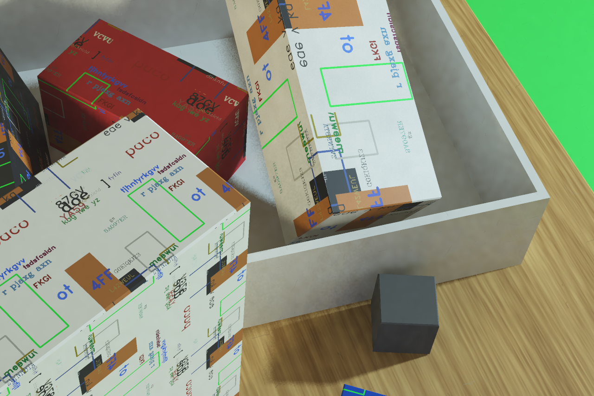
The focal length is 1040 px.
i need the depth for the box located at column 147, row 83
It's about 0.682 metres away.
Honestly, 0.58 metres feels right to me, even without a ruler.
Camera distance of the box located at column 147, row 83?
0.682 metres or so.
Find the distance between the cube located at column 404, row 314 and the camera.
The depth is 0.634 metres.
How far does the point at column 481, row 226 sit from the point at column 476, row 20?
It's about 0.262 metres.
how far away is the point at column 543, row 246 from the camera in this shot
Close to 0.718 metres.
